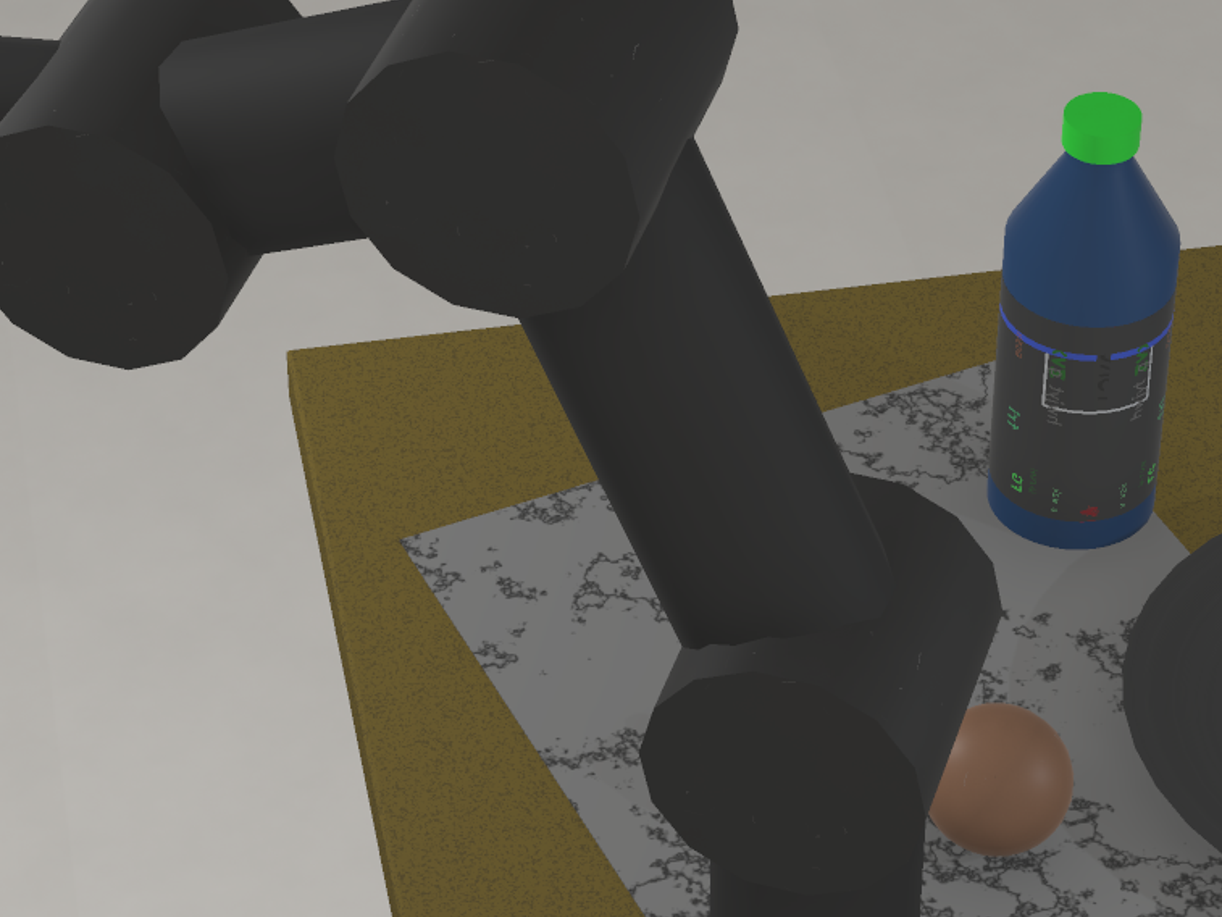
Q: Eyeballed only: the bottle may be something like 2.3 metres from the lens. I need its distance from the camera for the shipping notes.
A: Around 1.69 metres
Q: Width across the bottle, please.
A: Around 0.07 metres
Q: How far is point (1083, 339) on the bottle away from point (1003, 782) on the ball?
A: Around 0.2 metres
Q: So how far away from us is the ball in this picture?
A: Around 1.58 metres
